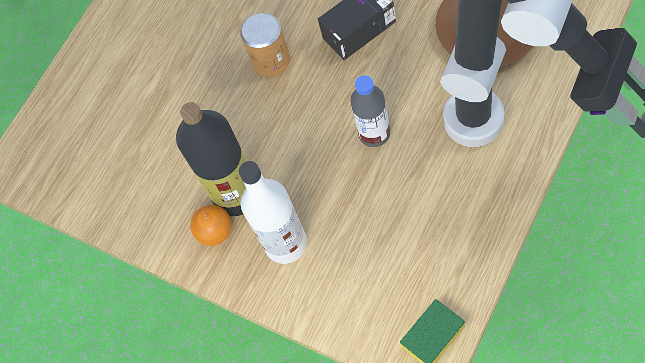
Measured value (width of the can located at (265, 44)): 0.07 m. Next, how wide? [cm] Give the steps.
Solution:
True size = 7.0 cm (given)
There's nothing to calculate: the width is 7.0 cm.
